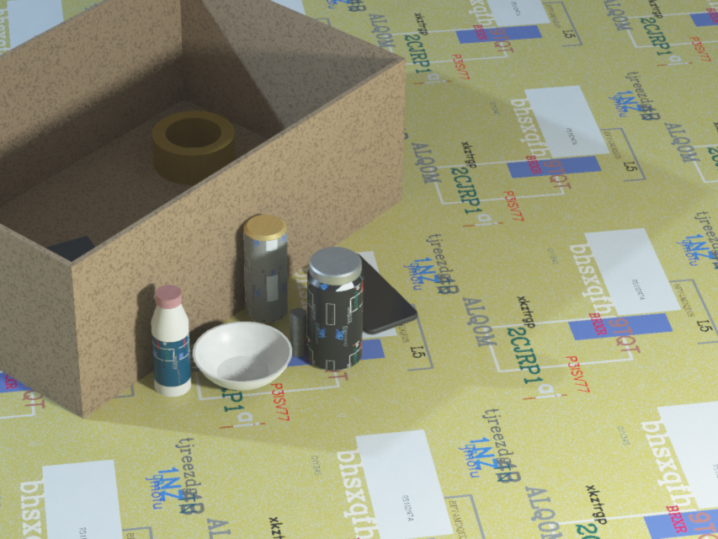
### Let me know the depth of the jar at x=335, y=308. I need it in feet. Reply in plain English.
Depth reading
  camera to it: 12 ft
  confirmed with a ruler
In camera coordinates, the jar at x=335, y=308 has a depth of 12 ft.

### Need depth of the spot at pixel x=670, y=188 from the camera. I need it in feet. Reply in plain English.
Along the camera's viewing axis, the spot at pixel x=670, y=188 is 13.7 ft out.

